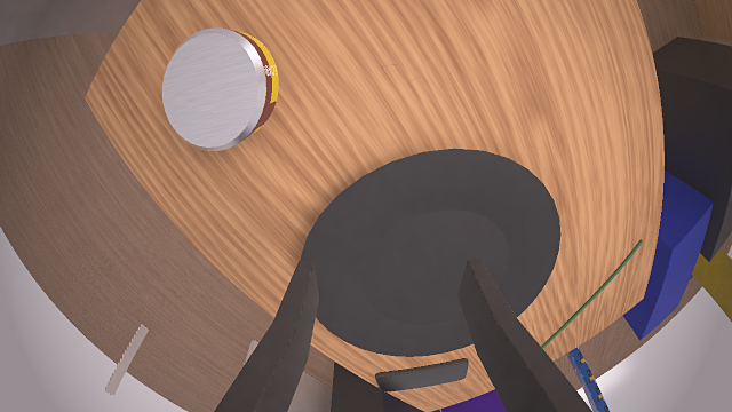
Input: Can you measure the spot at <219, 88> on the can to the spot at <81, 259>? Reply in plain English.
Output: The distance is about 93 inches.
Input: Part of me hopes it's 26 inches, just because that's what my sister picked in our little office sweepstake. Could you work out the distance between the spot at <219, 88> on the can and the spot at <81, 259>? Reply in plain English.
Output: roughly 93 inches
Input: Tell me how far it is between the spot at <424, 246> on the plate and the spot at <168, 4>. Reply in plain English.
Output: approx 12 inches
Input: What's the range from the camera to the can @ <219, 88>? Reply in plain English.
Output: Somewhere near 6 inches.
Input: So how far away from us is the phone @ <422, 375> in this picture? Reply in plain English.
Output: Roughly 14 inches from the viewpoint.
